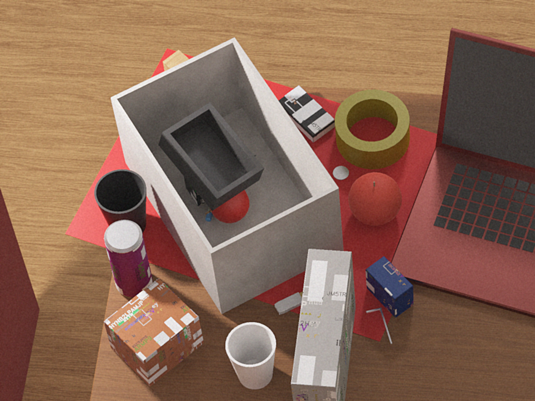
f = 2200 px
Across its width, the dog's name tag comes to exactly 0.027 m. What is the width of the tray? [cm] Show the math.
Depth ~ 313.8 cm
Edge pixels: (181, 120), (240, 192)
Apparent span = sqrt((240 - 181)**2 + (192 - 120)**2) = 93 px
True span = depth * apparent span / focal length = 313.8 * 93 / 2200 = 13.3 cm
